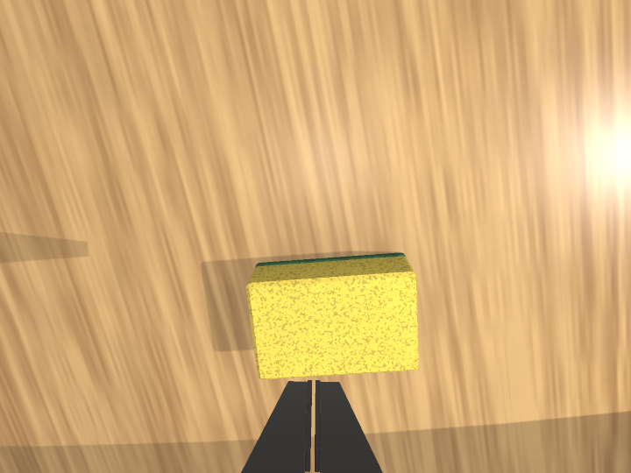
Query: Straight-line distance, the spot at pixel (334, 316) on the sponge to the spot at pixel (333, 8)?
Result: about 16 cm
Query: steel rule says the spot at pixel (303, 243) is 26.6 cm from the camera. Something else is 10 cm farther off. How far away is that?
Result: 36.6 cm
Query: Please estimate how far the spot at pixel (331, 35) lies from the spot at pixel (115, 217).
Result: about 16 cm
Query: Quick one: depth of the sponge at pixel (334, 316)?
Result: about 23.9 cm
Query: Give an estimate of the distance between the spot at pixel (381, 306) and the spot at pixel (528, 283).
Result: about 9.8 cm
